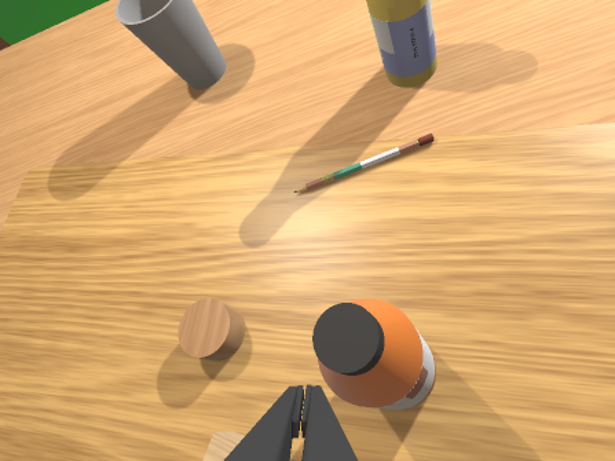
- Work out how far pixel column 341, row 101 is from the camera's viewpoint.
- 422 millimetres
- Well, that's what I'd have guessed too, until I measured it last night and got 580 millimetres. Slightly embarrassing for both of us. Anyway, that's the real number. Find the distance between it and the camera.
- 580 millimetres
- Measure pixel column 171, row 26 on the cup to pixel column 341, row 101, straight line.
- 243 millimetres
